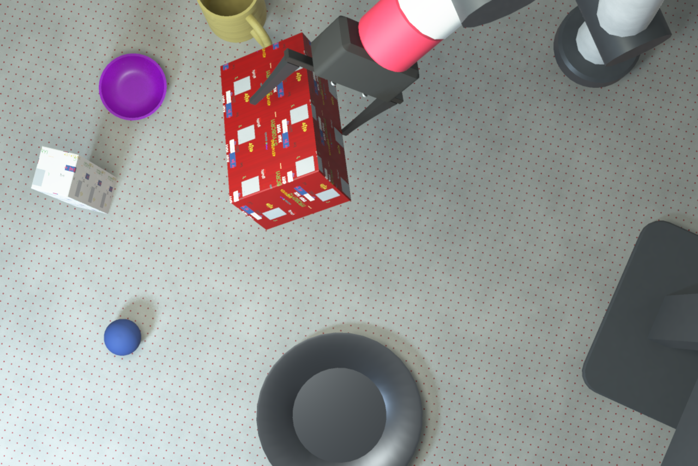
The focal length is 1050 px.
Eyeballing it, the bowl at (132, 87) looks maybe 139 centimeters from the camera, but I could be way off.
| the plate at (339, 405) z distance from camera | 123 centimeters |
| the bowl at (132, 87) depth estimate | 126 centimeters |
